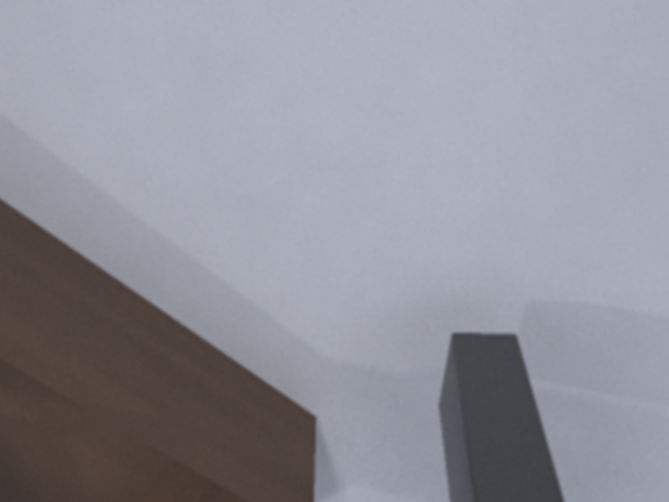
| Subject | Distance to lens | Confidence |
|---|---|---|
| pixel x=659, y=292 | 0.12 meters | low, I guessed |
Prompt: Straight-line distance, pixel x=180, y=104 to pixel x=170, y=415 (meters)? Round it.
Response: About 0.04 meters, straight-line.

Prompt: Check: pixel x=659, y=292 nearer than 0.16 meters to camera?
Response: Yes

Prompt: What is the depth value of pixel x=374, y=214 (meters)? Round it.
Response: It's roughly 0.1 meters from the lens.

